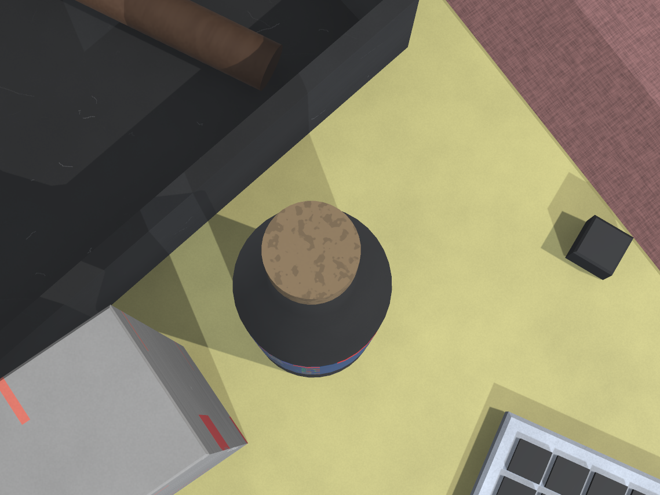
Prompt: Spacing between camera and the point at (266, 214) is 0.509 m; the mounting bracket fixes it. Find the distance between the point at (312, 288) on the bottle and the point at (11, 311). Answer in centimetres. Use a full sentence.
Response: A straight line from the point at (312, 288) on the bottle to the point at (11, 311) would be 22.8 cm long.

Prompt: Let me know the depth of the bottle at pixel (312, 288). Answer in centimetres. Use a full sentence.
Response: Relative to the camera, the bottle at pixel (312, 288) sits at a depth of 31 cm.

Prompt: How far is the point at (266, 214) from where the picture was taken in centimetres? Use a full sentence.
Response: Measured from the camera, the point at (266, 214) is 50.9 cm away.

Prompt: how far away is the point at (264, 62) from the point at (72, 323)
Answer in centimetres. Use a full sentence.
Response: A straight line from the point at (72, 323) to the point at (264, 62) would be 12.8 cm long.

